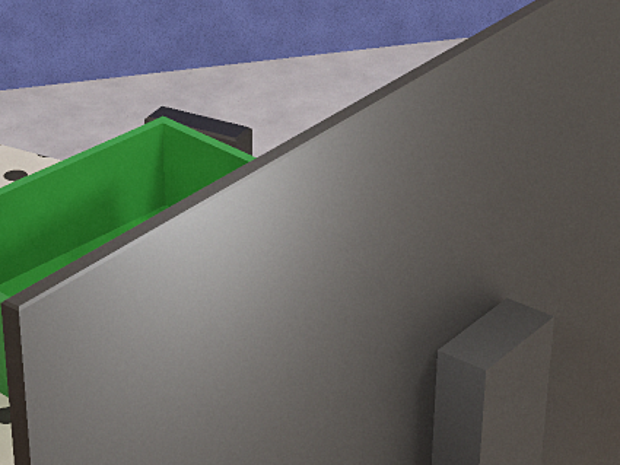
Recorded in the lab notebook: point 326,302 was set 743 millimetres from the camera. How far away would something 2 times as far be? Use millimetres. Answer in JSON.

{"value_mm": 1486}

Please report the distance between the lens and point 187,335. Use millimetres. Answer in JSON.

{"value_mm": 675}

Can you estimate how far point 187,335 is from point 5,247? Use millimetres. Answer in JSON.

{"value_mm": 738}

